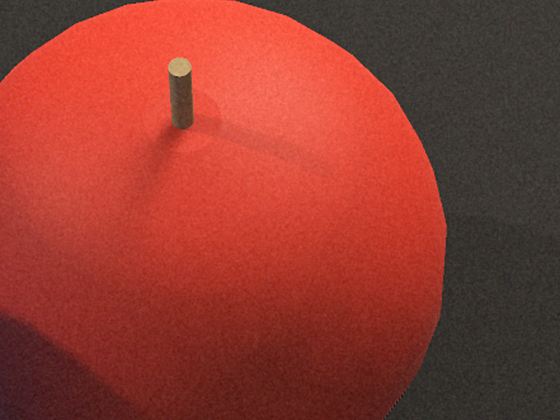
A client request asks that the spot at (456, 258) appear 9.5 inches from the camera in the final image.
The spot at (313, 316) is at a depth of 14.4 inches.
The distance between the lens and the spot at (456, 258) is 16.6 inches.
